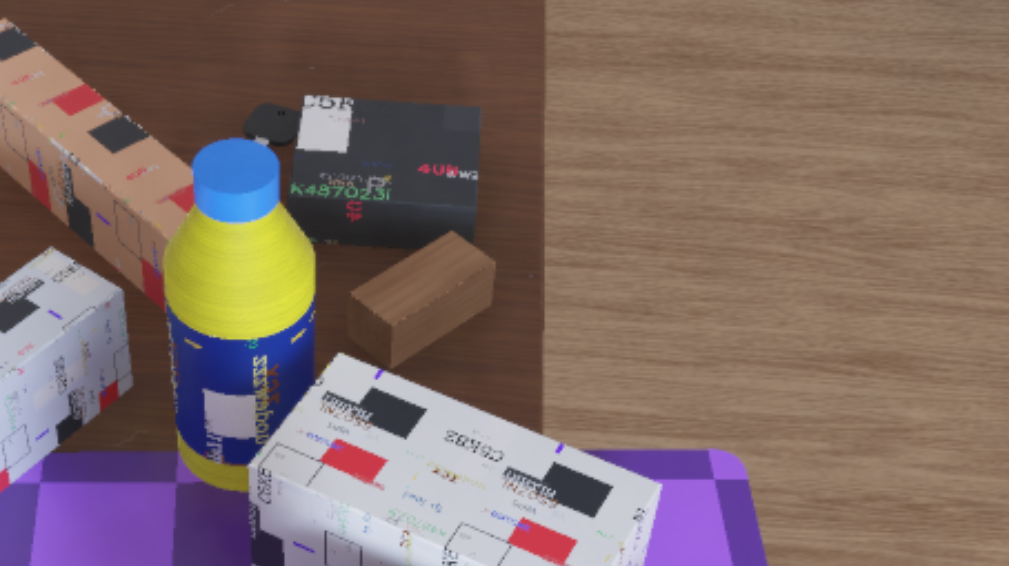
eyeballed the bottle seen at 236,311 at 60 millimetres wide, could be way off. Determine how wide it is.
Maybe 53 millimetres.

